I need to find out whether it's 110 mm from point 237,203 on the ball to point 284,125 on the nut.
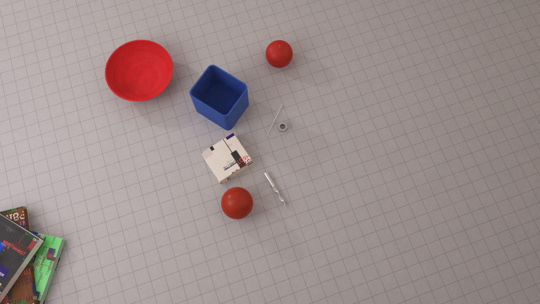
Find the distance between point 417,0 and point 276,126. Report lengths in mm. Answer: Around 477 millimeters.
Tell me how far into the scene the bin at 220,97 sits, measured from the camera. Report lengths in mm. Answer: 1052 millimeters, roughly.
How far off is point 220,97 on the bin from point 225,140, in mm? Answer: I get 117 millimeters.
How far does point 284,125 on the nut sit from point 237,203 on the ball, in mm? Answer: My estimate is 219 millimeters.
